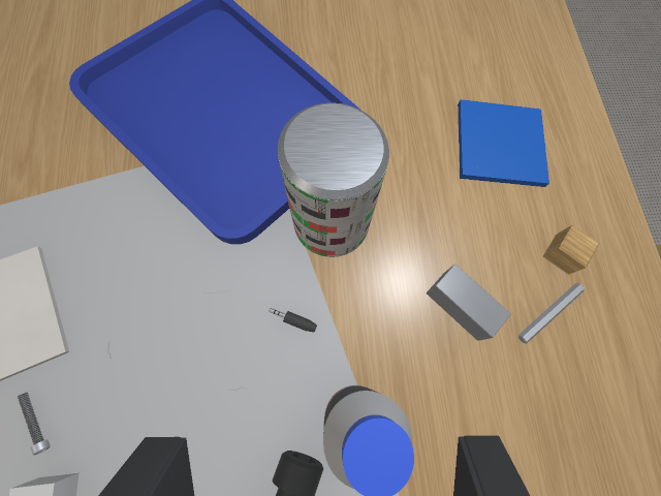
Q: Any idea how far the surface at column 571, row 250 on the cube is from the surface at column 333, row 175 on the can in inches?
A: 8.9 inches
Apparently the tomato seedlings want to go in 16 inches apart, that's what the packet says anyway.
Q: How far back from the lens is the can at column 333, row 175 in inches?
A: 8.4 inches
